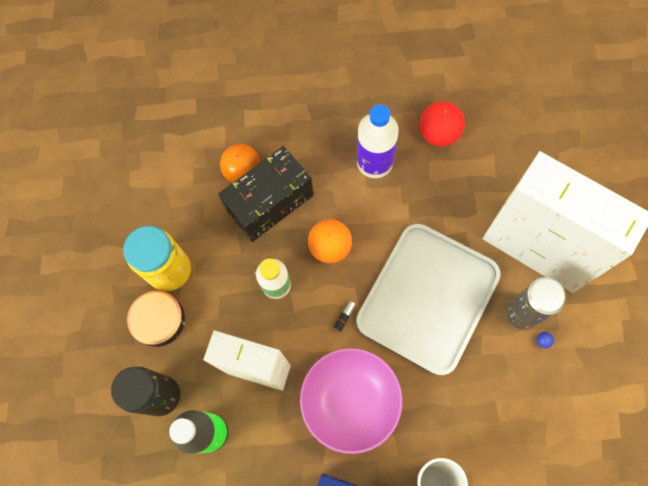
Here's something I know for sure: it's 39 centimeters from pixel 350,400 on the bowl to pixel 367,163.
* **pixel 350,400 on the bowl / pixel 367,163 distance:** 39 centimeters.
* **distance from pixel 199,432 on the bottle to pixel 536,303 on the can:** 50.1 centimeters.
